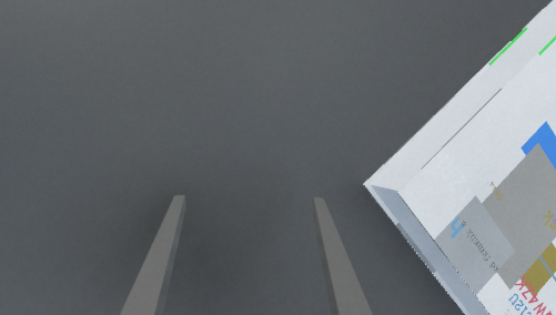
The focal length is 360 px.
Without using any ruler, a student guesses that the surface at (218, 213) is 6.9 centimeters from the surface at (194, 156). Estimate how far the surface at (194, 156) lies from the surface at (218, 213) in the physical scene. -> Approx. 2.4 centimeters
